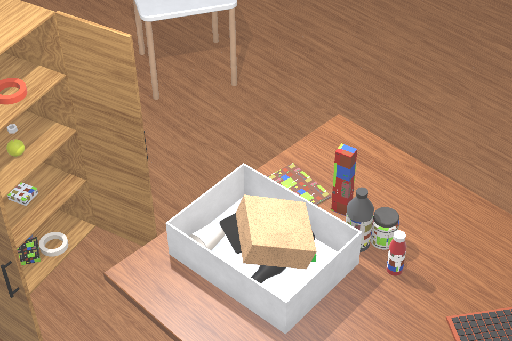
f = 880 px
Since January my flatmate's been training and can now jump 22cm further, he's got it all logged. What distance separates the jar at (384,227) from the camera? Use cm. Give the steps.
True span ≈ 11.1 cm
Endpoints: (382, 248), (387, 207)
Span in the image = √((387 - 382)² + (248 - 207)²) = 41 px
Distance from the camera = focal length × true span / span in the image = 880 × 11.1 / 41 = 238.2 cm
